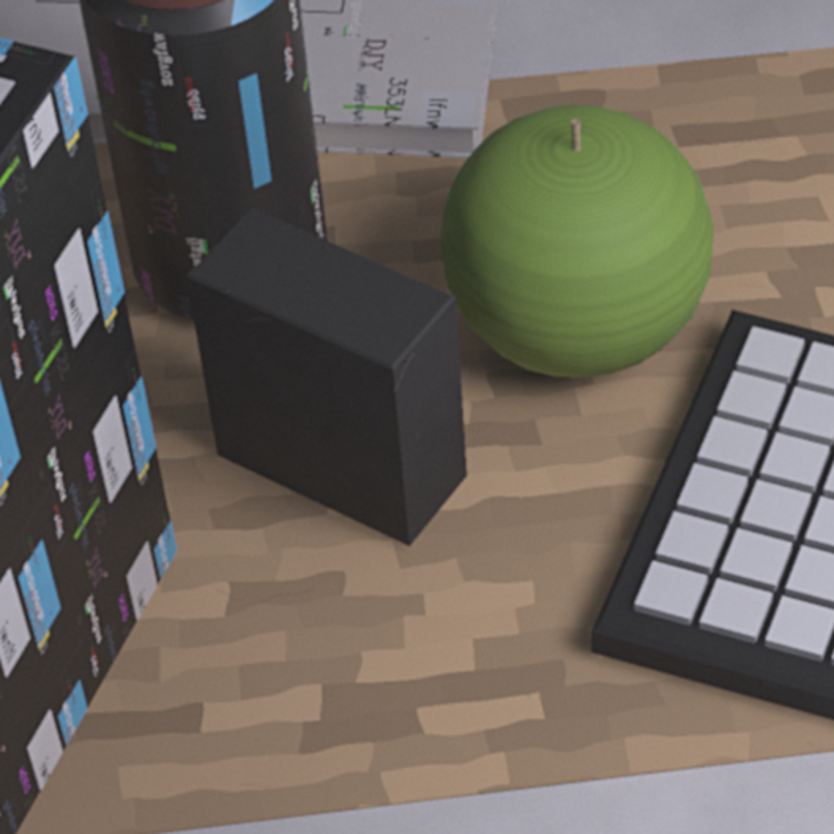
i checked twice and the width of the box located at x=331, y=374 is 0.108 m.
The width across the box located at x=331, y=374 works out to 0.108 m.
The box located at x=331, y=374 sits 0.936 m from the camera.
